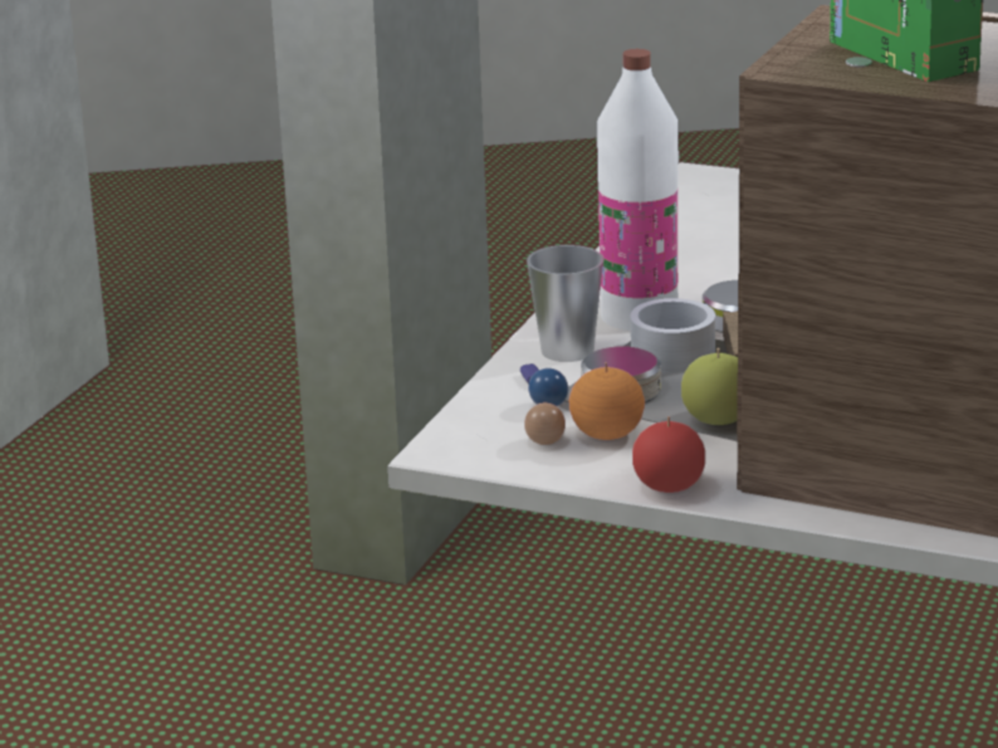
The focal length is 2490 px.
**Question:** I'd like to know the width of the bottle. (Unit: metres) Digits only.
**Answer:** 0.09

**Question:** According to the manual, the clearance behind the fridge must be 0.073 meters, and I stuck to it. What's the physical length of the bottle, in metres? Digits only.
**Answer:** 0.29

